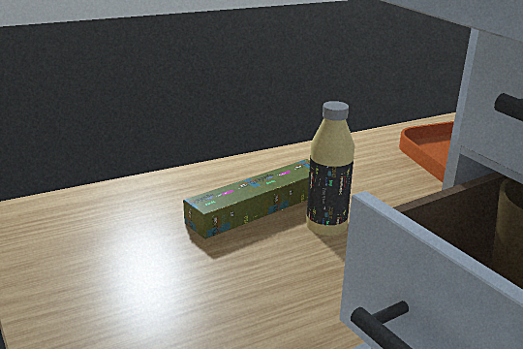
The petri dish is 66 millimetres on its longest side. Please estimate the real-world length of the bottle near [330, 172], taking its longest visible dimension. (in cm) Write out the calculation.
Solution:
Depth ≈ 76.6 cm
Endpoints: (327, 235), (335, 101)
Apparent size = sqrt((335 - 327)^2 + (235 - 101)^2) = 134 px
Focal length ≈ 620 px
True size = depth * apparent size / focal length = 76.6 * 134 / 620 = 16.6 cm
